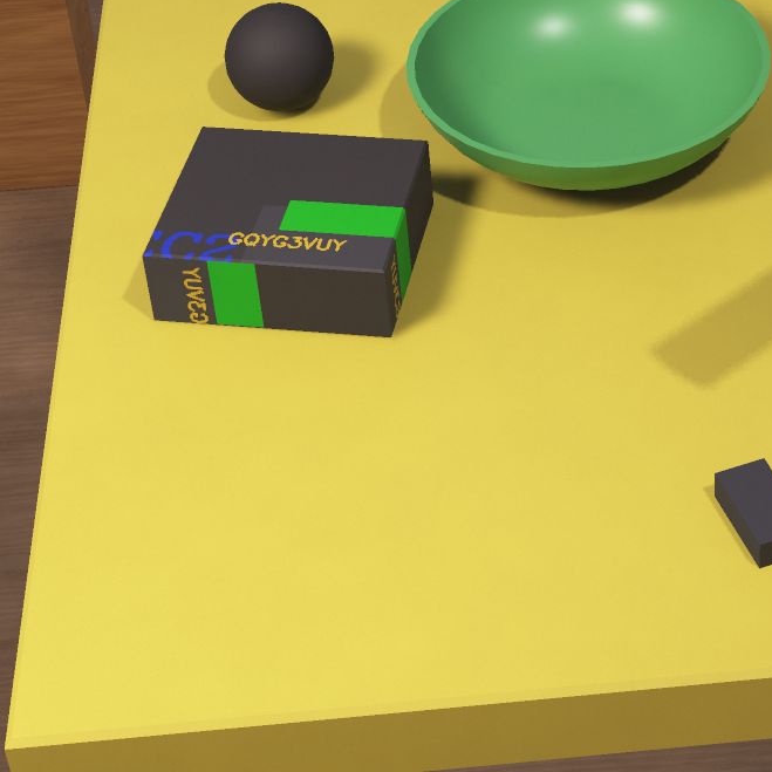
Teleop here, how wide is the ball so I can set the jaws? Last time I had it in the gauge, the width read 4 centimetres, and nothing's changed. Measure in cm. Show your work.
True span ~ 4.0 cm (given)
No estimate is needed, so the answer is 4.0 cm.
